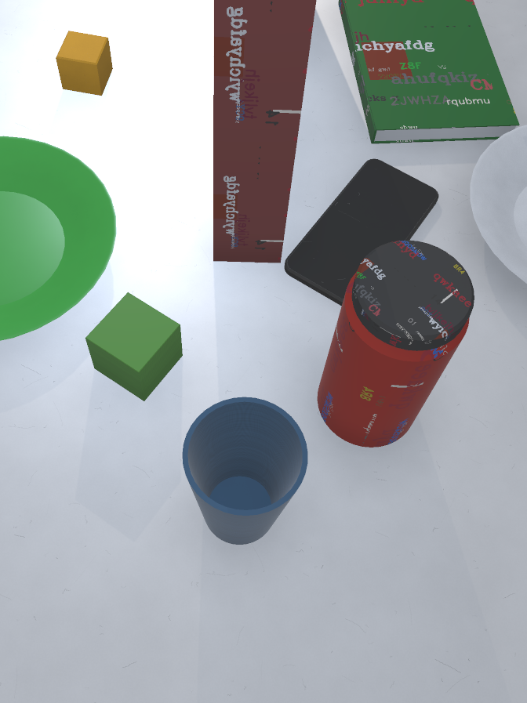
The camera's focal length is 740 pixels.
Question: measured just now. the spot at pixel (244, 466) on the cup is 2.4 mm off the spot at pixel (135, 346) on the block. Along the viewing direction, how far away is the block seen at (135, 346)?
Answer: 494 mm

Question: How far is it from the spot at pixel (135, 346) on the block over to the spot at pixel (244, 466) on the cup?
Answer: About 108 mm, going by the photo. Is 2.4 mm a typo?

